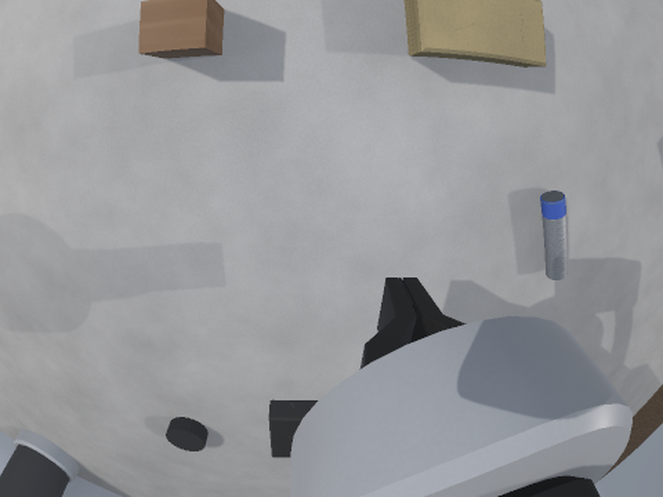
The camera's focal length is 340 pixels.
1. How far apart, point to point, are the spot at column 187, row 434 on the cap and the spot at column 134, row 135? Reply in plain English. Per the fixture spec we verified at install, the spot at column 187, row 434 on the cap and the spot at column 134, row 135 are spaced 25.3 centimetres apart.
The stated value is 25.3 centimetres.
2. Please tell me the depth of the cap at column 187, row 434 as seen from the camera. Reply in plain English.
The depth is 25.8 centimetres.
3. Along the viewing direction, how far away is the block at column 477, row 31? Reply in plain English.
The camera is 13.2 centimetres from the block at column 477, row 31.
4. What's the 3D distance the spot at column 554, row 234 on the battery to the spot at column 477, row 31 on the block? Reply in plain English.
It comes to 13.5 centimetres.
